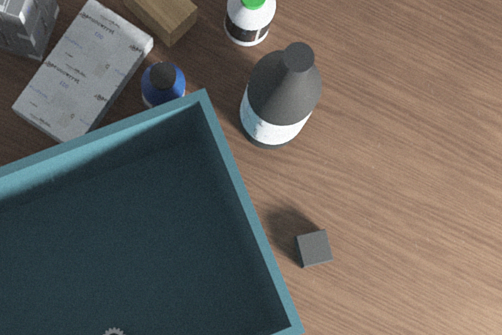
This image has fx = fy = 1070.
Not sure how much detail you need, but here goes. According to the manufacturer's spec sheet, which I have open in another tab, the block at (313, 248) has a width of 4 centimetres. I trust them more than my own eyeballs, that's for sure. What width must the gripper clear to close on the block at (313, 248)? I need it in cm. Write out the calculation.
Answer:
True size ≈ 4.0 cm (your figure)
No estimate is needed, so the answer is 4.0 cm.
